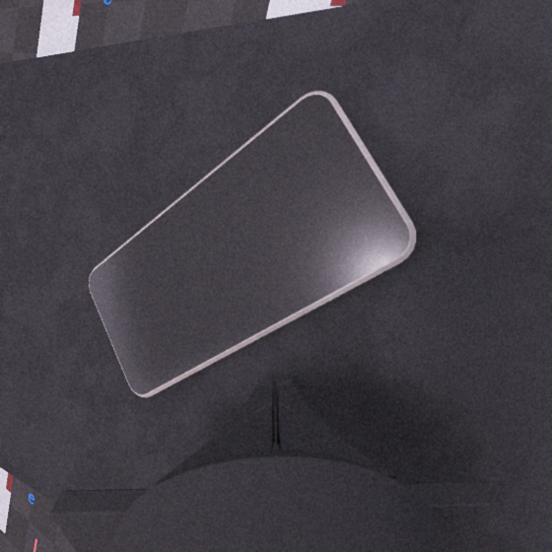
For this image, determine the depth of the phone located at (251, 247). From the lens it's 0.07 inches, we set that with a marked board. That 0.07 inches doesn't fit this picture. I'd estimate 5.2 inches.
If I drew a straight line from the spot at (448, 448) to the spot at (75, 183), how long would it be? Approximately 8.7 inches
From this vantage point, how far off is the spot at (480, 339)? Approximately 4.3 inches
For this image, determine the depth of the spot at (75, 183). Approximately 7.2 inches
